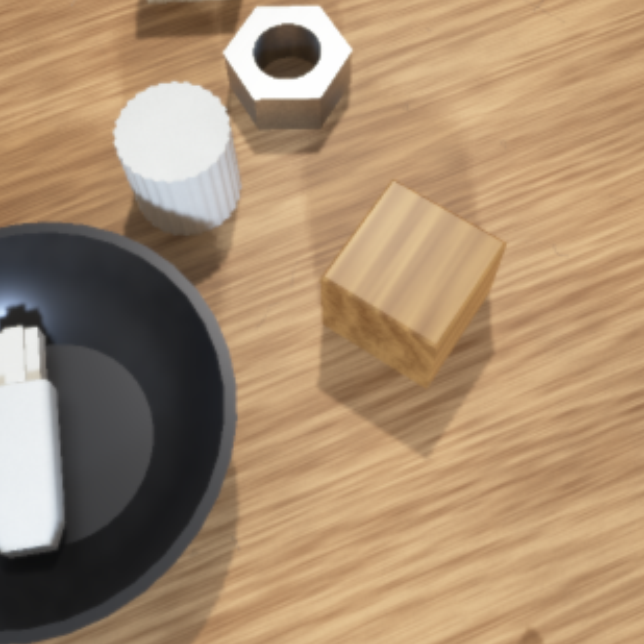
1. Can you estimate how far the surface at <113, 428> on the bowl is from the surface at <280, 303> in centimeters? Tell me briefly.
Straight line: 5.6 cm.
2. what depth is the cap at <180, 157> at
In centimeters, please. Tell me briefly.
Roughly 25.4 cm from the viewpoint.
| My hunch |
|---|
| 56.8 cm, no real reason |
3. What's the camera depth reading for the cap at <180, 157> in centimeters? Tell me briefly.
That's 25.4 cm.
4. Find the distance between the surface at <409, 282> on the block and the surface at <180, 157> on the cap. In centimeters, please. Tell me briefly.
Just about 6.8 cm.
